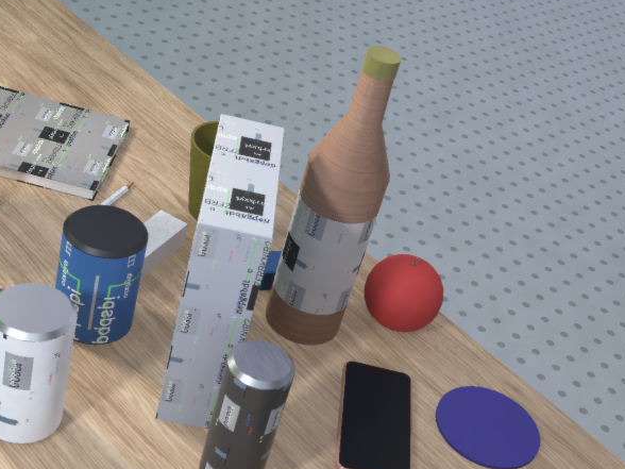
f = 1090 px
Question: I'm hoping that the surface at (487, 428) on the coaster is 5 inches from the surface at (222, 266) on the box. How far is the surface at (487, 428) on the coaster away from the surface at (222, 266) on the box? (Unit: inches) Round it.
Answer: about 13 inches

